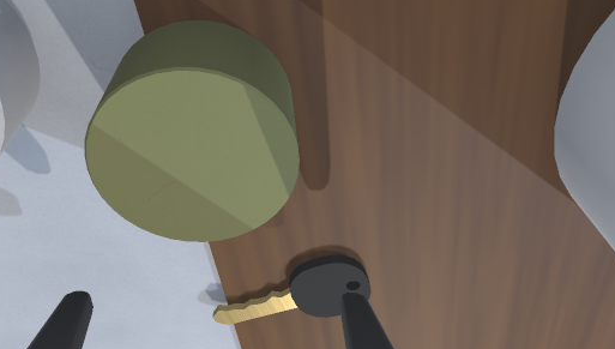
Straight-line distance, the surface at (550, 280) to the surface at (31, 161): 5.9 inches.
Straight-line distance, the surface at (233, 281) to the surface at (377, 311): 1.8 inches.
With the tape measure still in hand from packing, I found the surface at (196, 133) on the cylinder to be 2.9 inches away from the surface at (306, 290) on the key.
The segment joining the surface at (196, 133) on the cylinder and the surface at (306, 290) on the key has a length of 2.9 inches.
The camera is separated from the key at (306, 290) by 5.9 inches.
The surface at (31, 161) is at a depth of 4.8 inches.
